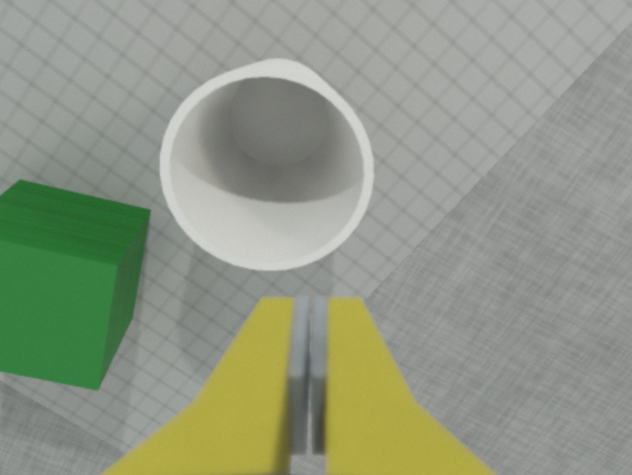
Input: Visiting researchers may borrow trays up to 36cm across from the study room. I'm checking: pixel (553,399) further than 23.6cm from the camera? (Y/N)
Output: Y
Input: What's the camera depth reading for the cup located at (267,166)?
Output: 28.6cm
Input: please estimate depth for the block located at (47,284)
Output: 25.1cm
